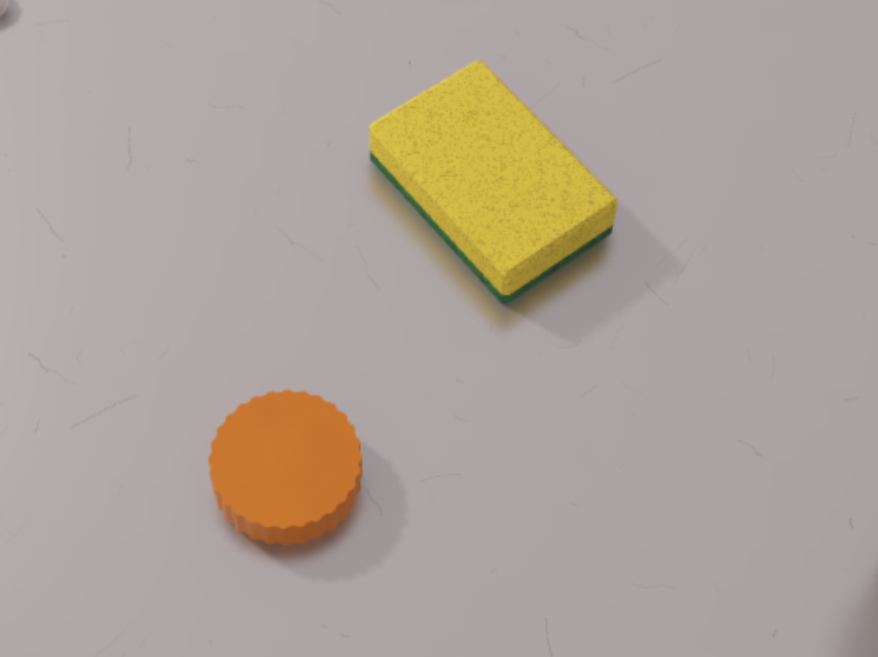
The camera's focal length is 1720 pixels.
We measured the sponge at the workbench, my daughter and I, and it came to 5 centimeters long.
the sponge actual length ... 5 centimeters
